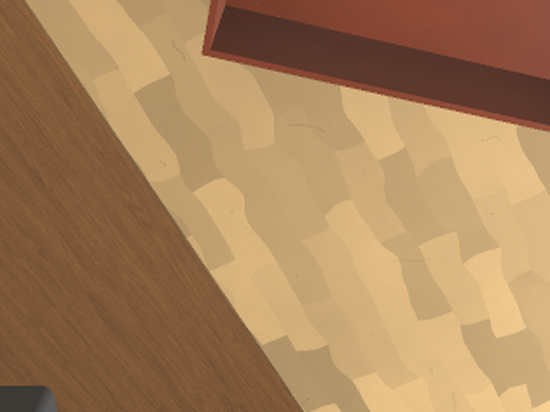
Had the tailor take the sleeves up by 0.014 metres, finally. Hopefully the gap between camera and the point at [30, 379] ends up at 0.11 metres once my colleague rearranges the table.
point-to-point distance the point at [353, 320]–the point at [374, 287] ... 0.024 metres
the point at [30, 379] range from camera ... 1.503 metres
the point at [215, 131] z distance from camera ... 0.384 metres
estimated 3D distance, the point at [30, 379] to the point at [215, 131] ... 1.236 metres
